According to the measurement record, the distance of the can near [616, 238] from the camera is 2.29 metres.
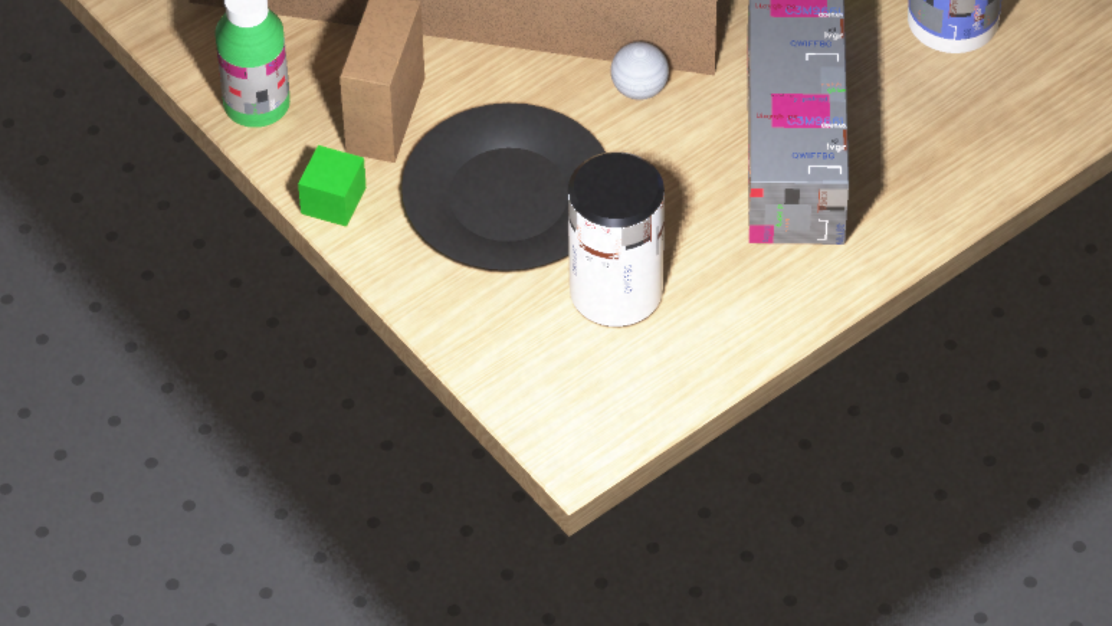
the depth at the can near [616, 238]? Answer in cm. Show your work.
Depth: about 229.0 cm, as given
No estimate is needed, so the answer is 229.0 cm.
